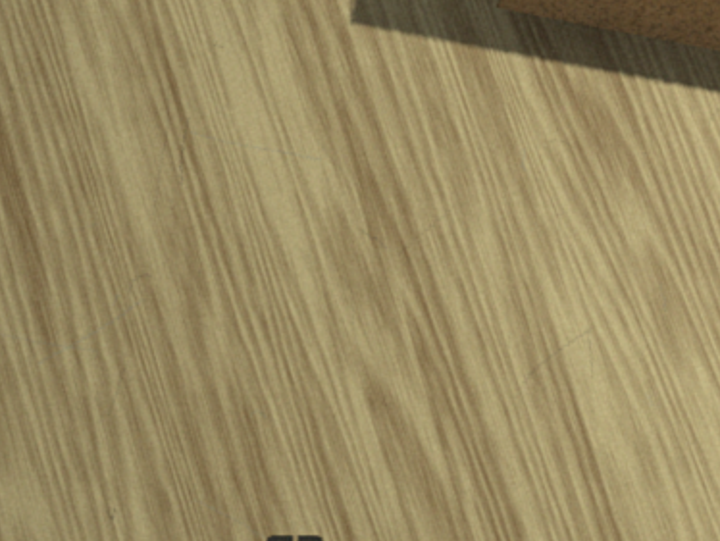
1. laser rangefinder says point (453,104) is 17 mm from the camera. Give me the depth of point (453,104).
About 216 mm, going by the photo. Is 17 mm a typo?
